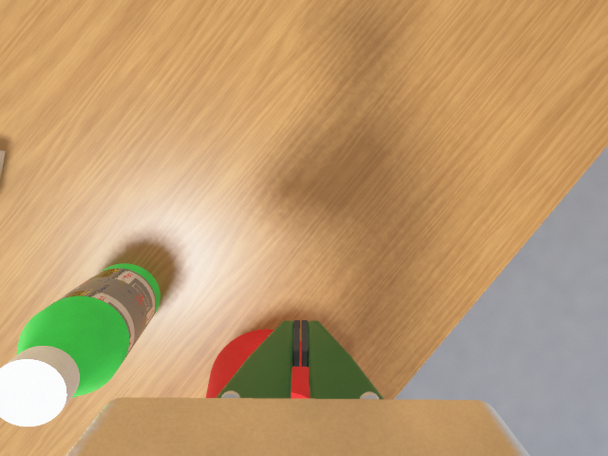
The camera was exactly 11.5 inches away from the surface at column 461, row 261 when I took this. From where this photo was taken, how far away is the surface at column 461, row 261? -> 11.5 inches
